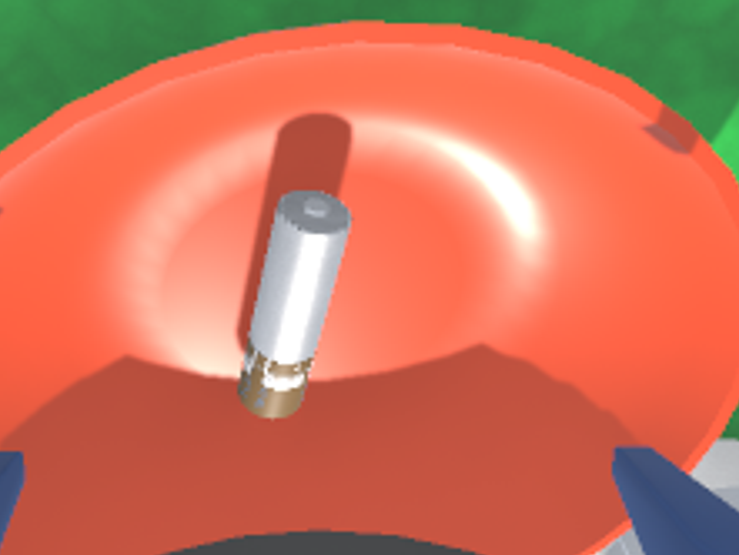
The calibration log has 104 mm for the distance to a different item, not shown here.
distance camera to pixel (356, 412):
217 mm
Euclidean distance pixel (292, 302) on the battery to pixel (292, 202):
19 mm
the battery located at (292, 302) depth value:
171 mm
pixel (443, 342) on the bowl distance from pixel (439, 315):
9 mm
